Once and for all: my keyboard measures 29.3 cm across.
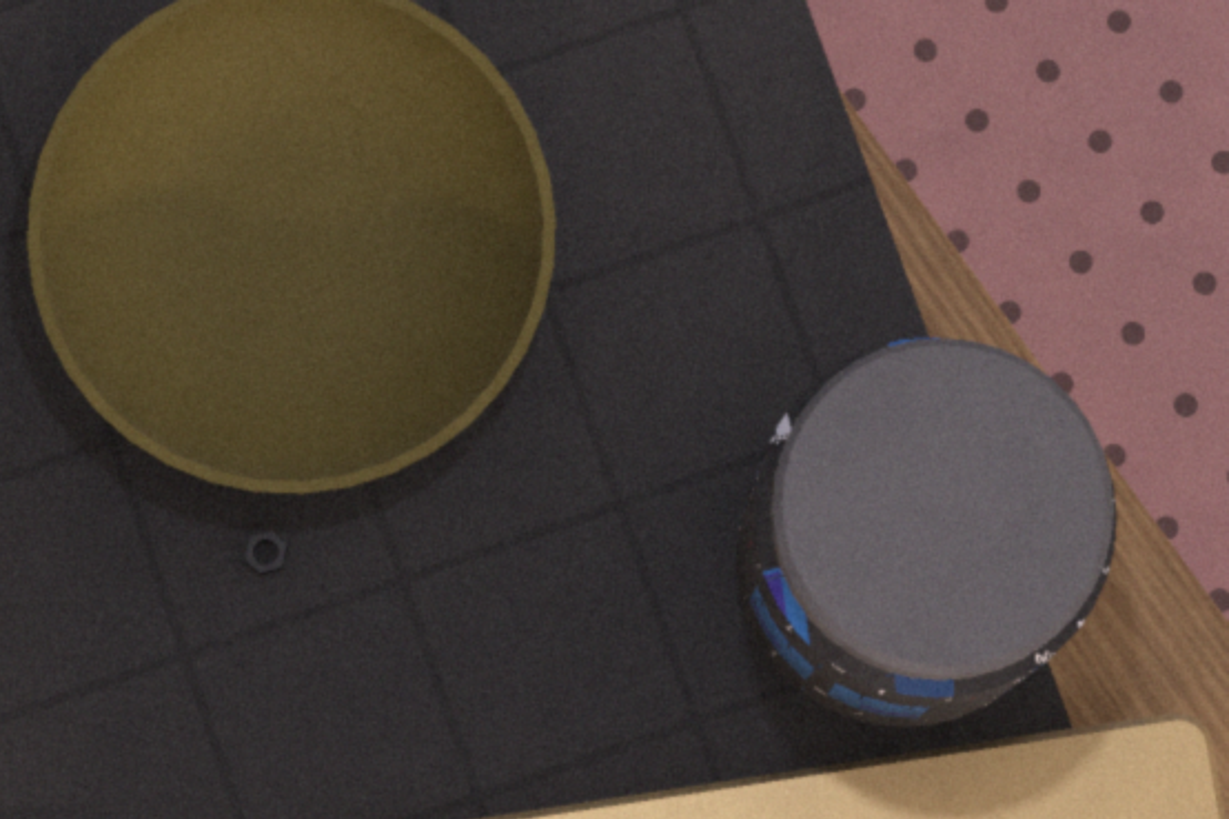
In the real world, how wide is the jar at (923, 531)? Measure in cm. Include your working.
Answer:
Depth: about 91.2 cm
Edge pixels: (794, 403), (1048, 658)
Apparent size = sqrt((1048 - 794)^2 + (658 - 403)^2) = 360 px
Focal length: about 3980 px
Actual size = depth * apparent size / focal length = 91.2 * 360 / 3980 = 8.2 cm
